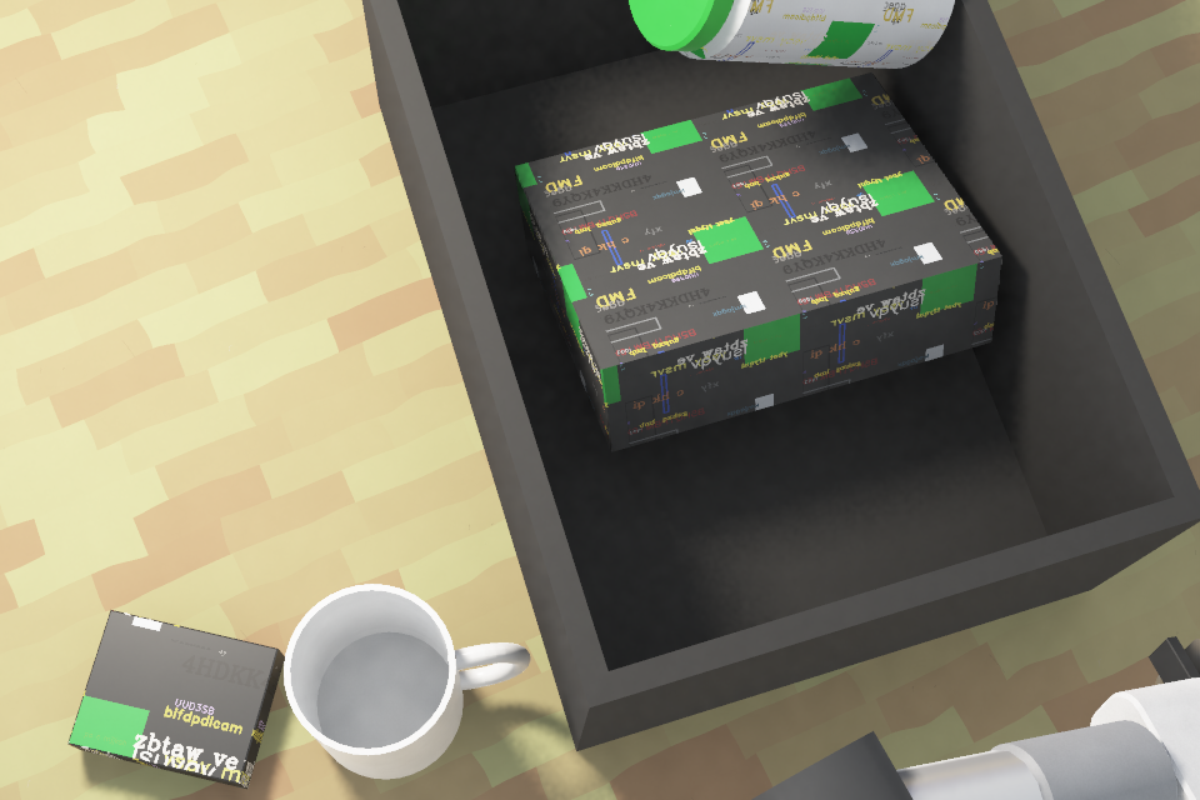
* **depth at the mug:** 90 centimeters
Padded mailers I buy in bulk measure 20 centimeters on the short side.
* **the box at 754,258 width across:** 22 centimeters
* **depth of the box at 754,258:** 87 centimeters
